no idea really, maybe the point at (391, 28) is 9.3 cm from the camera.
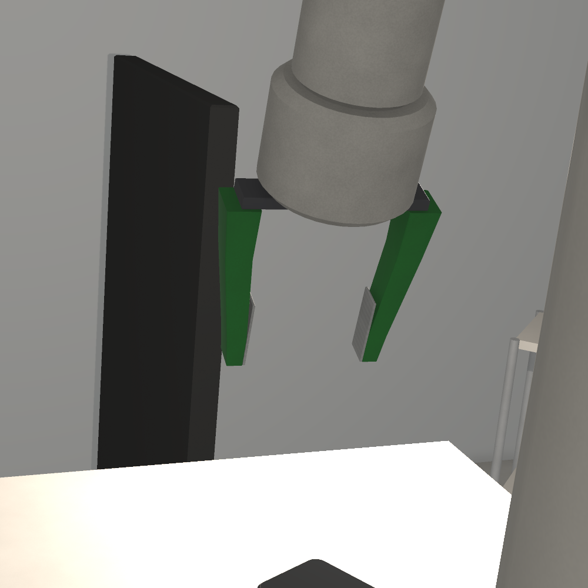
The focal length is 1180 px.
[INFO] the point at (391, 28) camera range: 45.9 cm.
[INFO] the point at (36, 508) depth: 92.3 cm.
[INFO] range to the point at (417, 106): 49.4 cm.
